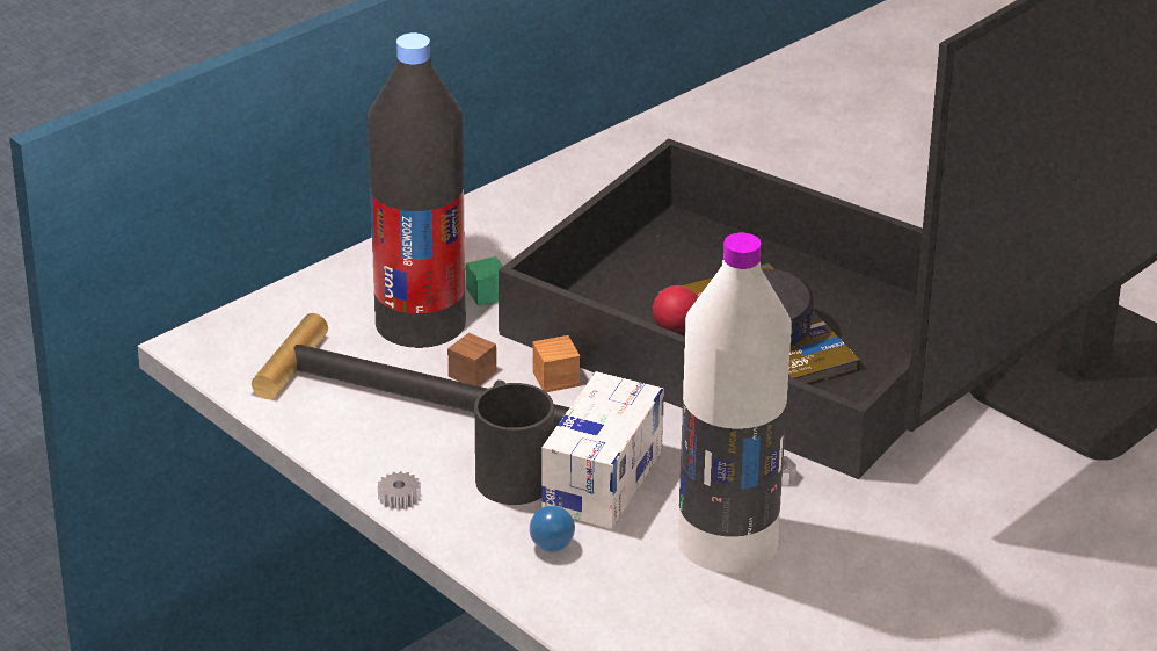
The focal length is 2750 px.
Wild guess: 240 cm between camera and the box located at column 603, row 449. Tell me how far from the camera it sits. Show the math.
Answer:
Real span: about 9.3 cm
Edge pixels: (561, 421), (645, 475)
Span in pixels = sqrt((645 - 561)^2 + (475 - 421)^2) = 100 px
Distance from the camera = focal length * real span / span in pixels = 2750 * 9.3 / 100 = 255.8 cm
